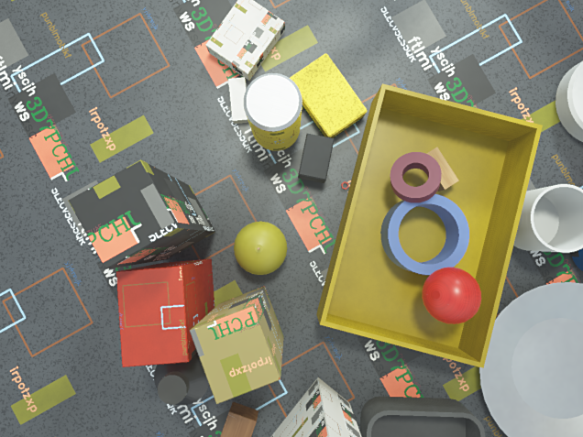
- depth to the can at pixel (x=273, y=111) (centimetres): 51
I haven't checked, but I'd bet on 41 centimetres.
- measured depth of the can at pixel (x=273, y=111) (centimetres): 51
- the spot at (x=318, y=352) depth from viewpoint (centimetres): 62
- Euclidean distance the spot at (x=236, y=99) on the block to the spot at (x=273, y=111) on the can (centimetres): 13
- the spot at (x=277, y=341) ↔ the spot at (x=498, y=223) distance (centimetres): 32
